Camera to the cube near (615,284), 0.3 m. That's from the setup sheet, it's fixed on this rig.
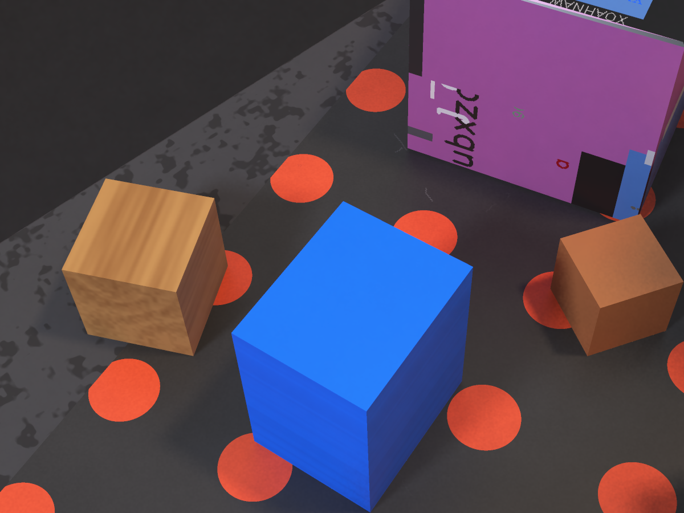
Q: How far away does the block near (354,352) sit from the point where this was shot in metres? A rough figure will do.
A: About 0.26 m.
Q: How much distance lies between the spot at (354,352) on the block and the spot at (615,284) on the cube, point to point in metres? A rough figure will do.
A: About 0.08 m.
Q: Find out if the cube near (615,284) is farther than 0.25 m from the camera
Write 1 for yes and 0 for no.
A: 1
